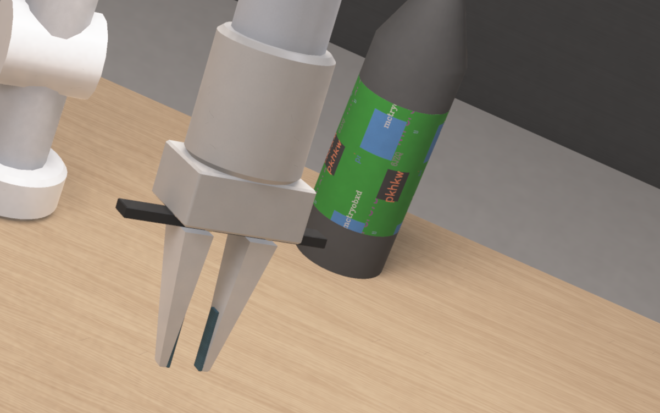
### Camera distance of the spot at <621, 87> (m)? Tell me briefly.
In camera coordinates, the spot at <621, 87> has a depth of 3.9 meters.

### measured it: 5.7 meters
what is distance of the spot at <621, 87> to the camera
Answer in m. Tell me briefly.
The spot at <621, 87> is at a depth of 5.7 meters.

